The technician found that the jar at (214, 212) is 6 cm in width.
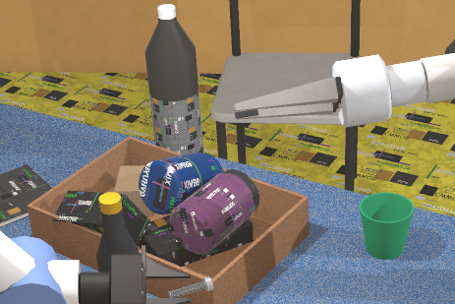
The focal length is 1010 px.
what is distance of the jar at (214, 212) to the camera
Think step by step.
Physical size = 6.0 cm (as stated)
Edge pixels: (198, 191), (232, 231)
Size in the image = √((232 − 198)² + (231 − 191)²) = 52 px
Depth = focal length × physical size ÷ size in the image = 1010 × 6.0 ÷ 52 = 116.5 cm
